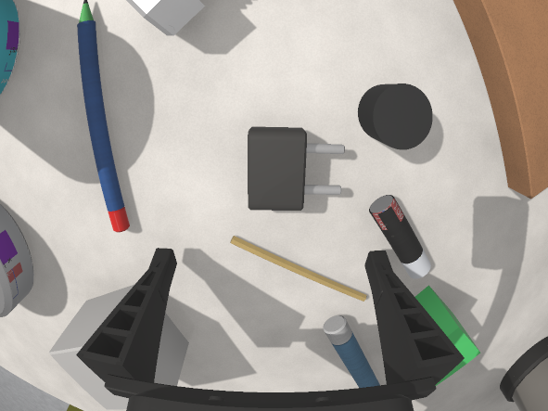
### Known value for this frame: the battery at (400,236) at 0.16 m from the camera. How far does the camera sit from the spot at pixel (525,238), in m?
0.183 m.

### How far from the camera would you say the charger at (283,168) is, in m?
0.143 m.

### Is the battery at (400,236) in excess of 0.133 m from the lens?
Yes.

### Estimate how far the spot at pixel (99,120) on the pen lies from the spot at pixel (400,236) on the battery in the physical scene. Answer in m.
0.177 m.

